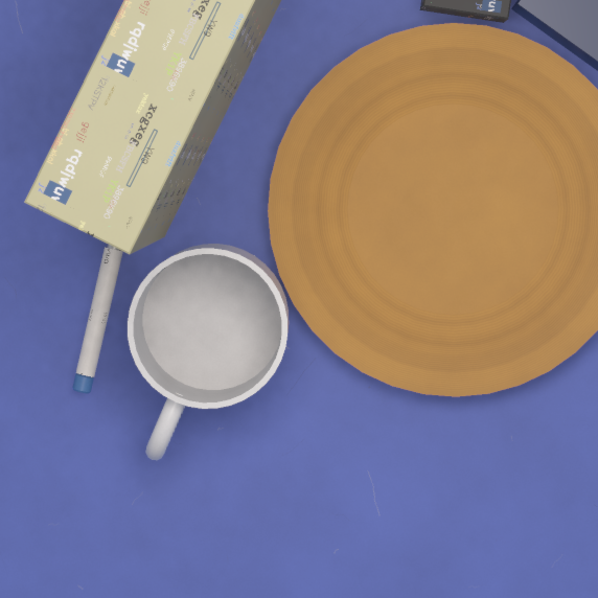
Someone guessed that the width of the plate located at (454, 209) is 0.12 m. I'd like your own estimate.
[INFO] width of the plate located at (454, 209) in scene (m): 0.2
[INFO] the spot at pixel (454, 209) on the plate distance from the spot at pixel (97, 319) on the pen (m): 0.2
